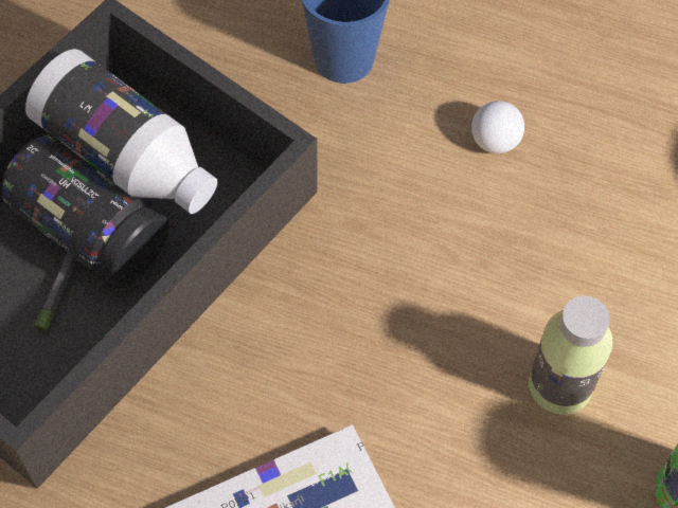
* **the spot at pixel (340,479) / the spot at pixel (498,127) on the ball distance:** 29 centimetres.
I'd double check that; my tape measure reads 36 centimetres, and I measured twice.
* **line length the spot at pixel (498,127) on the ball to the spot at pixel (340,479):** 36 centimetres.
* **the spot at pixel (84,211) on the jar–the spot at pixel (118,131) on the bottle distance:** 8 centimetres.
